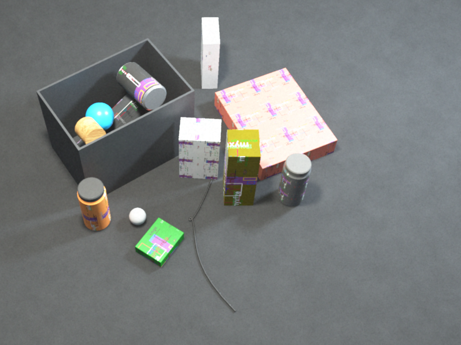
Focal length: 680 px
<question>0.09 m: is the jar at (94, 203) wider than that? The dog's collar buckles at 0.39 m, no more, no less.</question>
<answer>No.</answer>
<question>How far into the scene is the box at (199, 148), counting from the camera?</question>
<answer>1.56 m.</answer>
